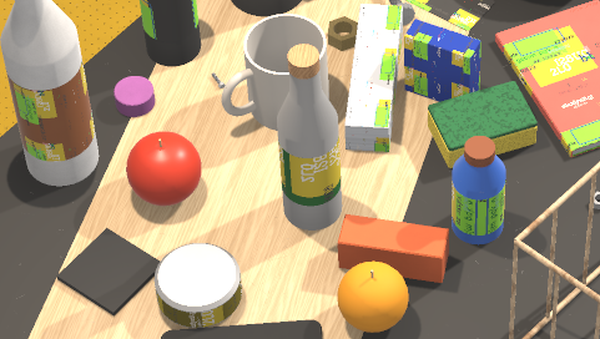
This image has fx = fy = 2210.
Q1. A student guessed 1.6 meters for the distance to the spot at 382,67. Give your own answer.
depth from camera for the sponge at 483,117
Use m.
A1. 2.29

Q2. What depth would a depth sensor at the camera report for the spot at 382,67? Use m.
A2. 2.33

